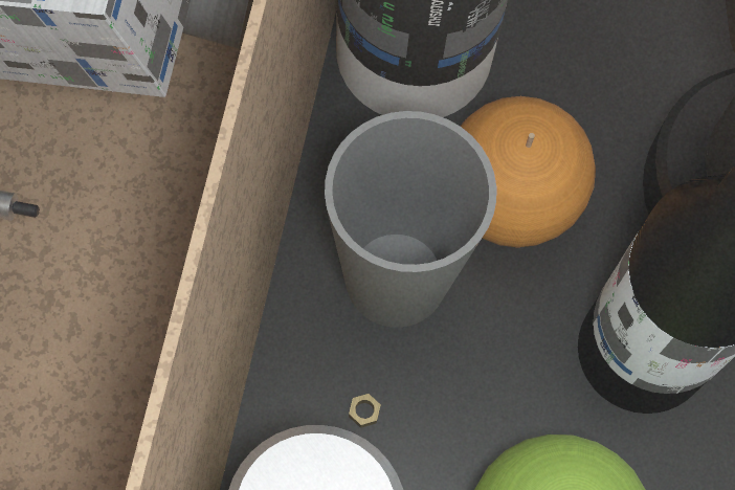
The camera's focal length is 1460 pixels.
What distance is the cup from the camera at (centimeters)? That's 65.4 cm.
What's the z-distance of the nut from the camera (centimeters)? The nut sits about 65.4 cm away.
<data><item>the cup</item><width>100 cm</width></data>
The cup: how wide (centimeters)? It looks closer to 6.5 cm, so I'd double-check that 100 cm.
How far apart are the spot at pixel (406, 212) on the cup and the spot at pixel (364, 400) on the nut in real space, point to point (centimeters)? About 8.7 cm.
